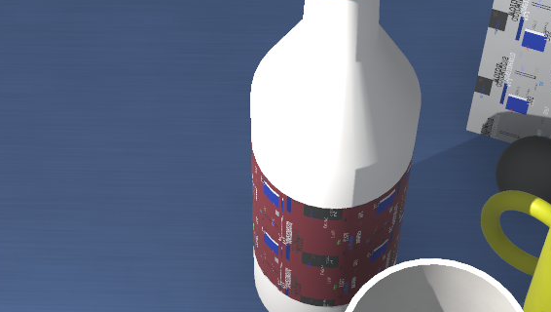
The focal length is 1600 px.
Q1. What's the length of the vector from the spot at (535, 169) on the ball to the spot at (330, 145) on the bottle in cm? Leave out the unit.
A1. 20.9

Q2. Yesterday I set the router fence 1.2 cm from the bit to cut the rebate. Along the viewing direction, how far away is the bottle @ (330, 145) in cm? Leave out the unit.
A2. 68.5

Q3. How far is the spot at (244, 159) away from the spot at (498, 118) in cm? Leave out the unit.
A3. 14.5

